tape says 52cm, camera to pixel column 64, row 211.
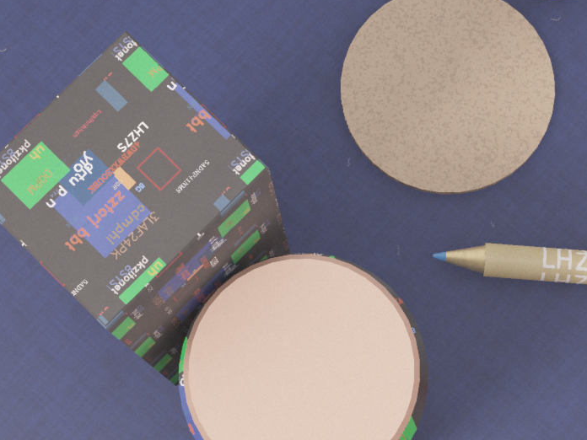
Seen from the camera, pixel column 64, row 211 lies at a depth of 52cm.
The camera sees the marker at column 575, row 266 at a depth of 69.4cm.
